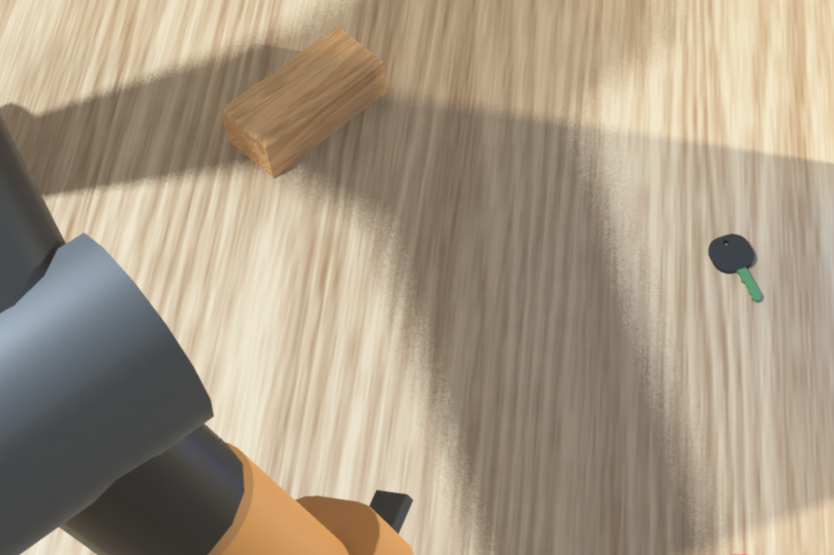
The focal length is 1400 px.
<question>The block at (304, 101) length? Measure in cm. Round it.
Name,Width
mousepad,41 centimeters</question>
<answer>11 centimeters.</answer>
